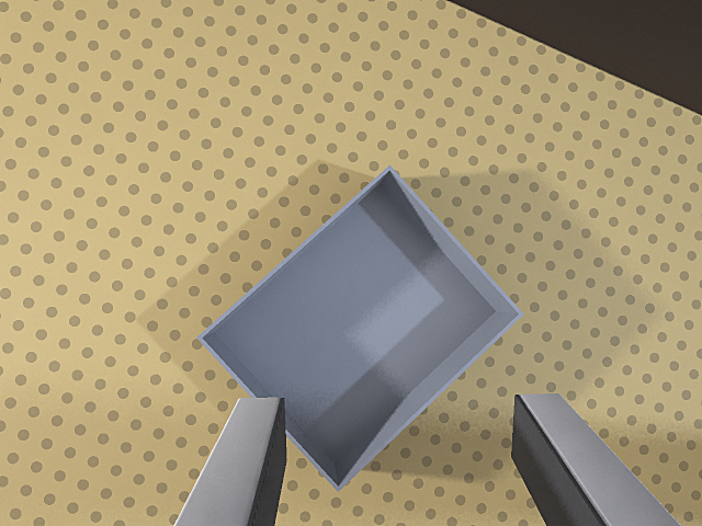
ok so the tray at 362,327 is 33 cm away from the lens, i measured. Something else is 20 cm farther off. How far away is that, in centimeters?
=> 53 cm
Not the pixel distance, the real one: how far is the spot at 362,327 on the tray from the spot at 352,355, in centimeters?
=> 1.8 cm
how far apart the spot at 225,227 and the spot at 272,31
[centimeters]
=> 12.6 cm
